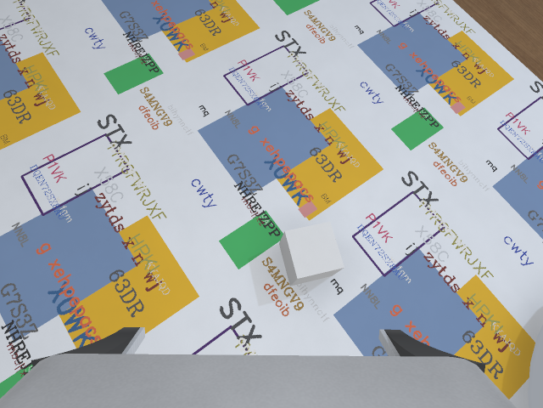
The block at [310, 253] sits 27.1 cm from the camera.
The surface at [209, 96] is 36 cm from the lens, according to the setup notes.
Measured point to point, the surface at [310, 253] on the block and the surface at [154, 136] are 18.5 cm apart.
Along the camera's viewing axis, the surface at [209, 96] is 36 cm out.
